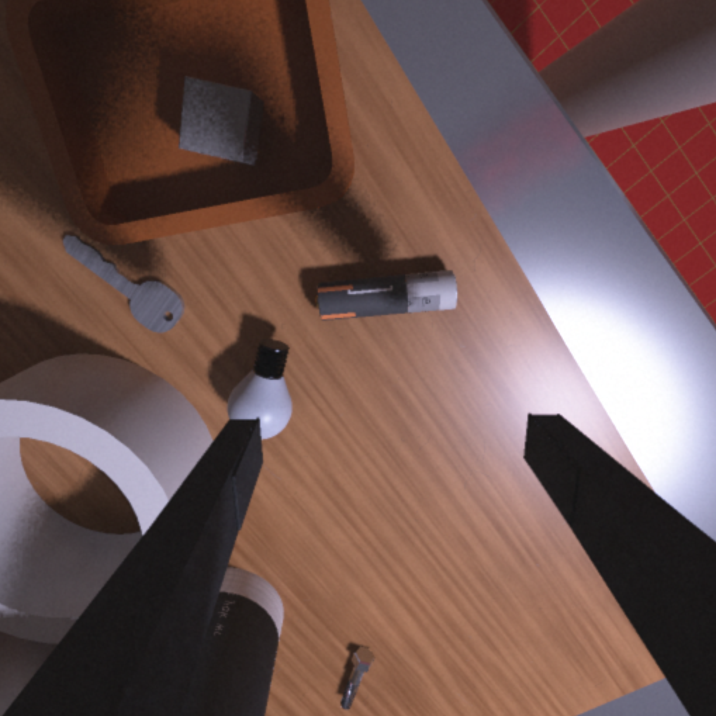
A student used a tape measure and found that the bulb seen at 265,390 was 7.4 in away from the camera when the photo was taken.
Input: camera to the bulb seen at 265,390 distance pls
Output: 7.4 in
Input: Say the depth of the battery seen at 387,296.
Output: 7.2 in
